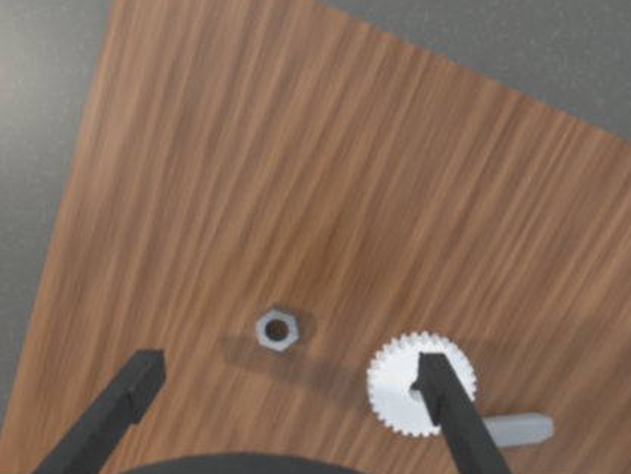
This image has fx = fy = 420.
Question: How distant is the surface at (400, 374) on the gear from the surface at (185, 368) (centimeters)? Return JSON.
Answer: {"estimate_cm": 9.3}

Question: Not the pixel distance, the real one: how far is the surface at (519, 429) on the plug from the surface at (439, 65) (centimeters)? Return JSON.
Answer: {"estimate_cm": 15.6}

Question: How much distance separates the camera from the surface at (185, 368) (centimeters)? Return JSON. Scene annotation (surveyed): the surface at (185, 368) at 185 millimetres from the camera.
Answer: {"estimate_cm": 18.5}

